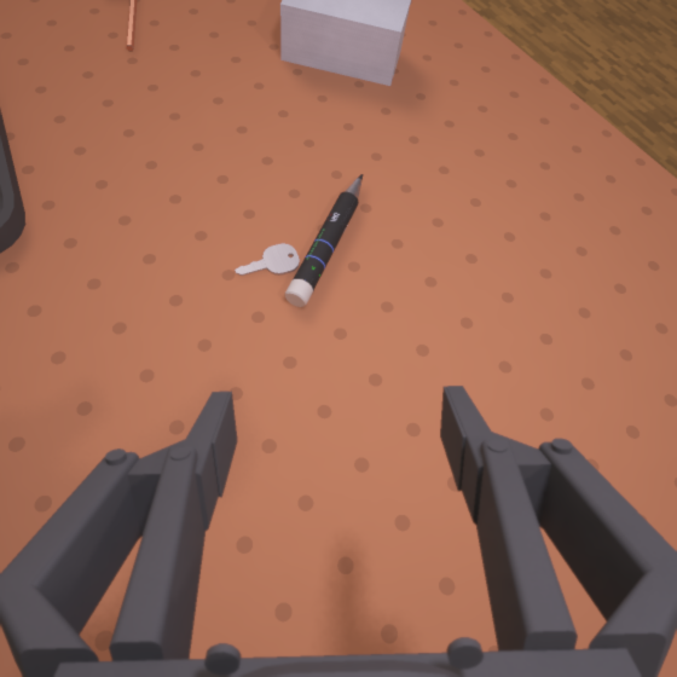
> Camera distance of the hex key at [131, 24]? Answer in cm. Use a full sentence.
Relative to the camera, the hex key at [131, 24] sits at a depth of 46.6 cm.
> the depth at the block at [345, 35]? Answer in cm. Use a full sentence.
Measured from the camera, the block at [345, 35] is 43.8 cm away.
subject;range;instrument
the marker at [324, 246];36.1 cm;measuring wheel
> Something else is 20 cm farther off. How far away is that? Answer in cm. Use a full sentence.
That comes to 56.1 cm.
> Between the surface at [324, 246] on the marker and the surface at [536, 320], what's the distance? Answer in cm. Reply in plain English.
Straight-line distance, the surface at [324, 246] on the marker to the surface at [536, 320]: 15.3 cm.
